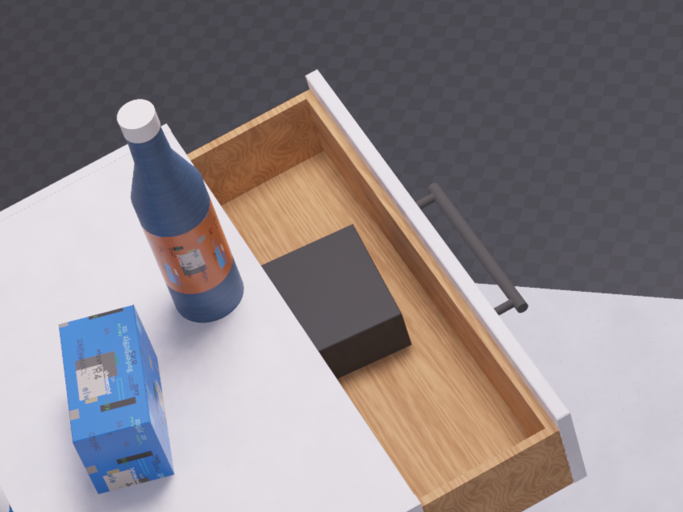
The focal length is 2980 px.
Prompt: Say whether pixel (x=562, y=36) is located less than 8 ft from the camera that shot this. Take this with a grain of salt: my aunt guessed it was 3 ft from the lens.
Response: no

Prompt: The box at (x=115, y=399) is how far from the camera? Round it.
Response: ~8 ft

